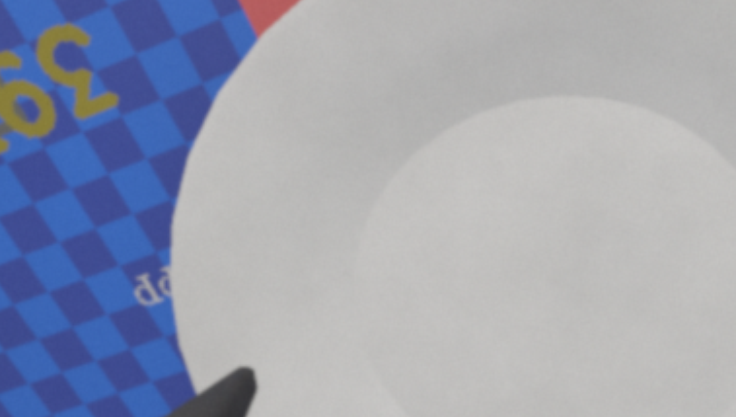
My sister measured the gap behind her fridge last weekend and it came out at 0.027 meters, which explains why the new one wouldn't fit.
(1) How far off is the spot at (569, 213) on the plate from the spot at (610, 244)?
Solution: 0.016 meters.
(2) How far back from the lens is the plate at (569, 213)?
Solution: 0.249 meters.
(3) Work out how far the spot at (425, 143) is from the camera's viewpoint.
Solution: 0.251 meters.
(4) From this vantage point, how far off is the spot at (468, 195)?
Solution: 0.254 meters.
